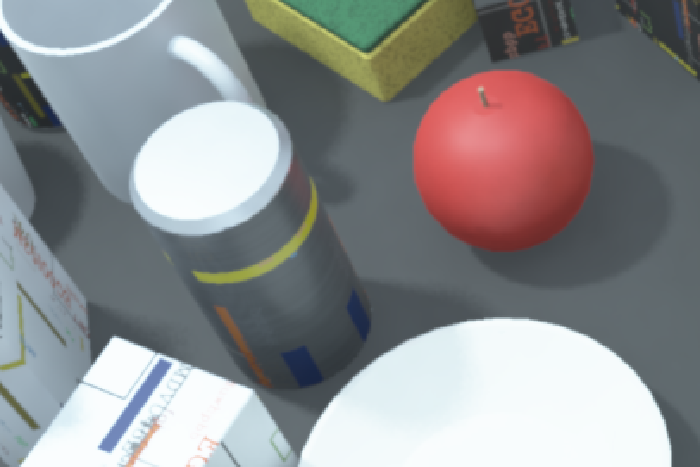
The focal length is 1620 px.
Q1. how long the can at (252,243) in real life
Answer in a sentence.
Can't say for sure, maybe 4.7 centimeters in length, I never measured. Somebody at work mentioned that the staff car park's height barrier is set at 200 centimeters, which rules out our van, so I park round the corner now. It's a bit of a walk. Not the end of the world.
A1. Along its longest axis, the can at (252,243) measures 13.1 centimeters.

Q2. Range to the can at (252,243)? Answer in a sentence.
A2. The can at (252,243) sits 62.4 centimeters from the camera.

